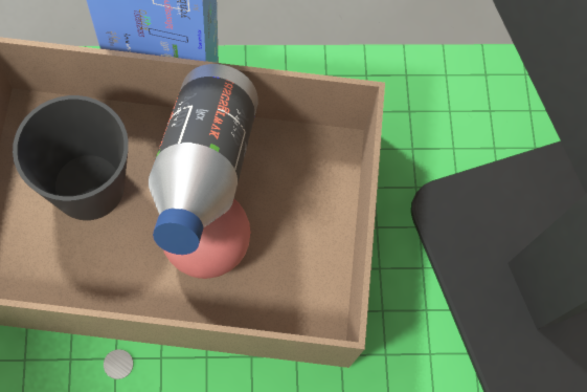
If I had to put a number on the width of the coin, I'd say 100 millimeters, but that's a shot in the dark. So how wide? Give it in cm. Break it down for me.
Depth: about 60.8 cm
Edges: (104, 364), (133, 364)
Size in the image = 133 - 104 = 29 px
Focal length: about 820 px
True size = depth * size in the image / focal length = 60.8 * 29 / 820 = 2.2 cm
